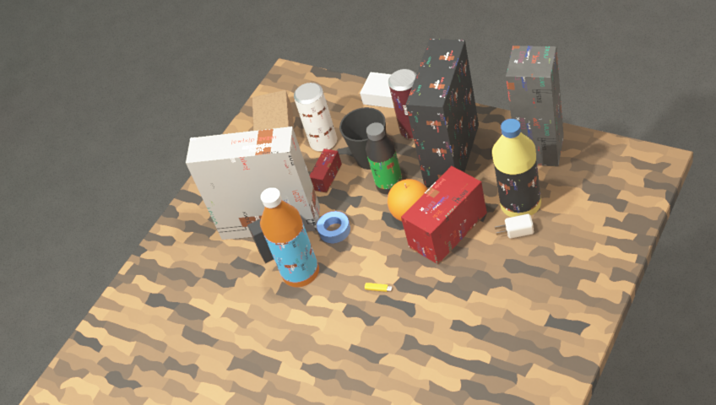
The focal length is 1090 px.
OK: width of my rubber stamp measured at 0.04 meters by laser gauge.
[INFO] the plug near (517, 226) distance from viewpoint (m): 1.8
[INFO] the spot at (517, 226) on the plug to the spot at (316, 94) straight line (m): 0.43
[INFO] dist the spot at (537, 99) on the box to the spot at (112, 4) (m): 2.18
